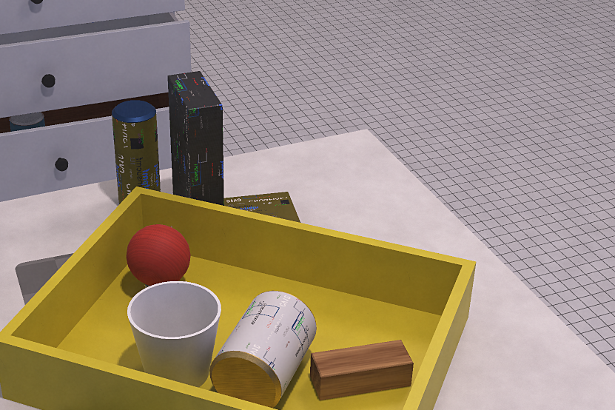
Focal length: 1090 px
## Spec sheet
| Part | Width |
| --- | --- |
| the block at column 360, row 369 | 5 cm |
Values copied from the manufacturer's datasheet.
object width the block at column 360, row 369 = 5 cm
